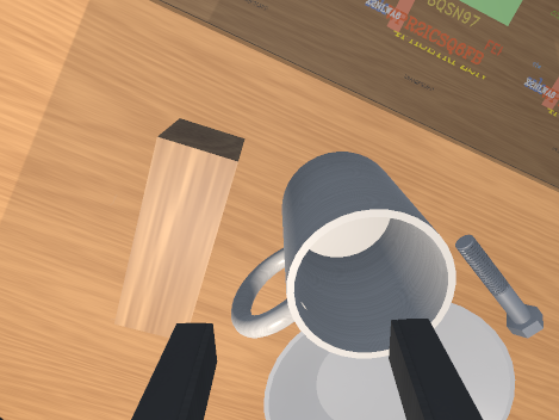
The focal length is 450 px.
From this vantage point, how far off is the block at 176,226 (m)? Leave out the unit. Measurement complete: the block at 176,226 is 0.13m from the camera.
0.13
